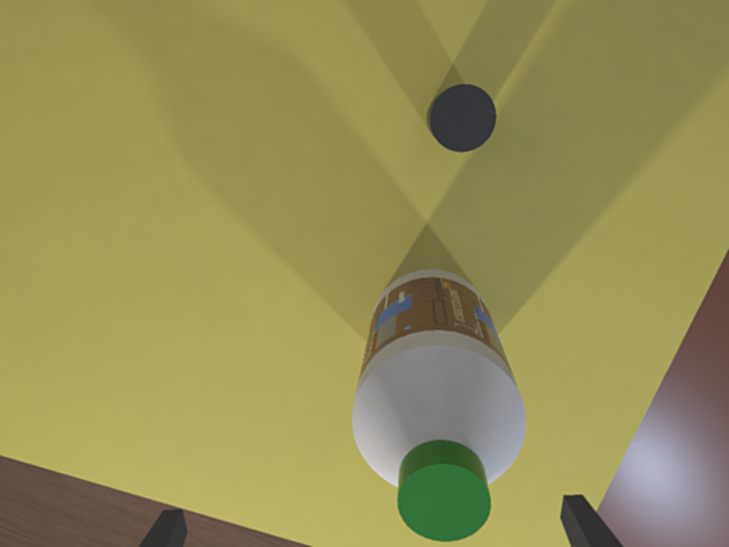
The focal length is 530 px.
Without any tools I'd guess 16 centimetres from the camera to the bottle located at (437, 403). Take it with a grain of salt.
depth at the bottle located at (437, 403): 19 centimetres
